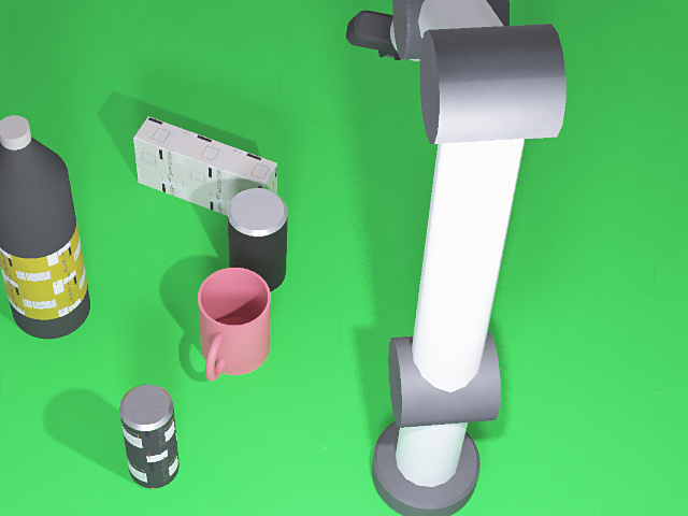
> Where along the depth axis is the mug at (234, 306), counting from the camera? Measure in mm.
1623 mm
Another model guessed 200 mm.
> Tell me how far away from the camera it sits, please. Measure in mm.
1623 mm
